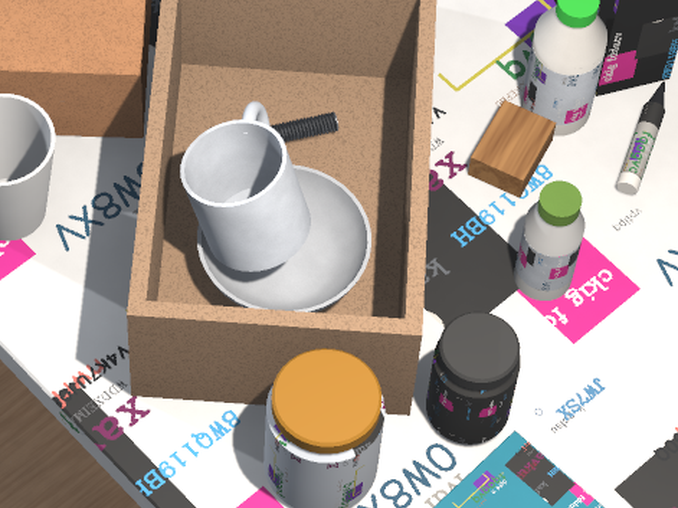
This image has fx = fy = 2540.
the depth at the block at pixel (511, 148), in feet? 6 ft.
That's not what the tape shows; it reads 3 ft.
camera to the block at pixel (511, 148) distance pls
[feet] 3 ft.
